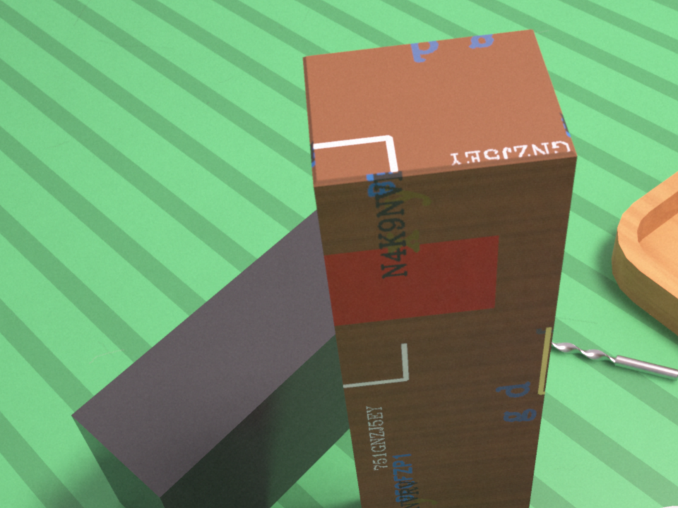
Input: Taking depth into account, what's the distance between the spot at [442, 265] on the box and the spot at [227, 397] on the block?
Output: 138 mm
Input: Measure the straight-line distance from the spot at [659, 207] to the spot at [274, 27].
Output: 248 mm
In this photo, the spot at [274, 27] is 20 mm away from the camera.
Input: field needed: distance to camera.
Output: Roughly 551 mm. The 20 mm figure must have the wrong number or unit.
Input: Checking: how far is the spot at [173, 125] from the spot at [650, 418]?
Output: 277 mm
